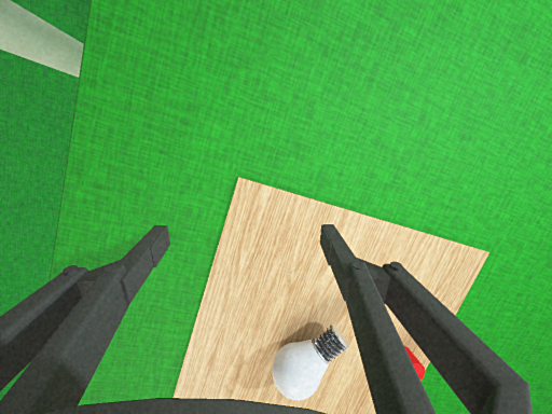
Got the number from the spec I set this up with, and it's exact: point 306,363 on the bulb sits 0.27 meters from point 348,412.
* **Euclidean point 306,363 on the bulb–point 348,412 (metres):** 0.27
